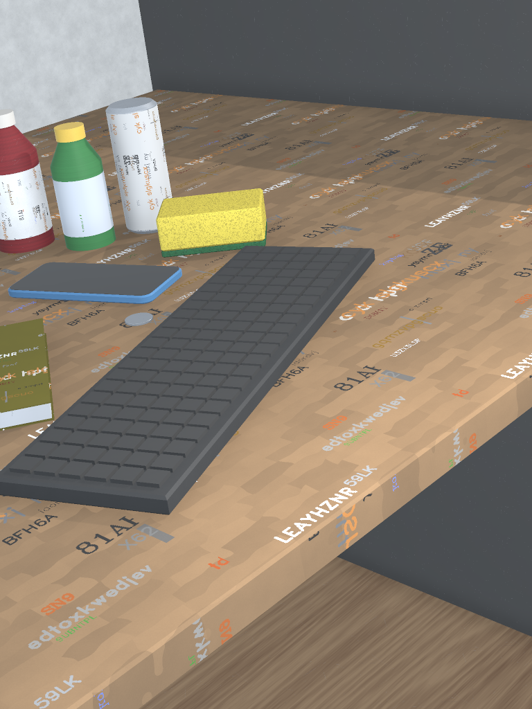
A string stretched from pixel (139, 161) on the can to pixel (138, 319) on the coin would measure 9.8 inches.
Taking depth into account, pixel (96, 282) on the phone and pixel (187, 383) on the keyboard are 10.9 inches apart.
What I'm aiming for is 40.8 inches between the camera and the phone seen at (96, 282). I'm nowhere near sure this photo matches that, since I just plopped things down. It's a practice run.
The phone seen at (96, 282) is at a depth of 43.4 inches.
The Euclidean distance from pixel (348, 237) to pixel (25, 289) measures 12.4 inches.
